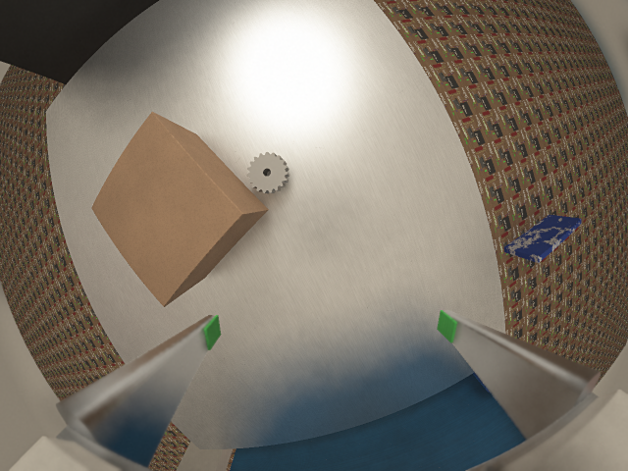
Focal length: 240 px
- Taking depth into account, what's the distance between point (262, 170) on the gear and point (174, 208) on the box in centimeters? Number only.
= 9.8
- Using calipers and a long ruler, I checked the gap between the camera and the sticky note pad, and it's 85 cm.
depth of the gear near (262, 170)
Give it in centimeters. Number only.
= 23.4
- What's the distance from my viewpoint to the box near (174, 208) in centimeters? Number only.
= 16.8
